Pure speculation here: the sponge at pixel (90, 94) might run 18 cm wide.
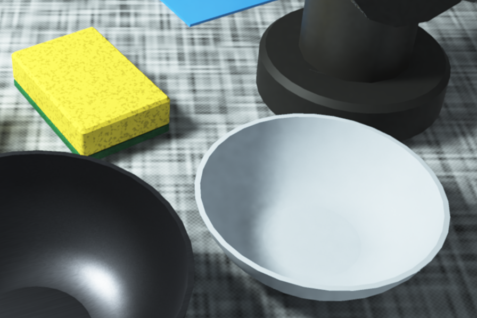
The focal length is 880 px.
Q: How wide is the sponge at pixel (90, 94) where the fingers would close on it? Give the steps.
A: Distance from the camera ≈ 59.8 cm
Endpoints: (50, 126), (128, 59)
Span in pixels = √((128 - 50)² + (126 - 59)²) = 103 px
Physical span = distance from the camera × span in pixels / focal length = 59.8 × 103 / 880 = 7.0 cm
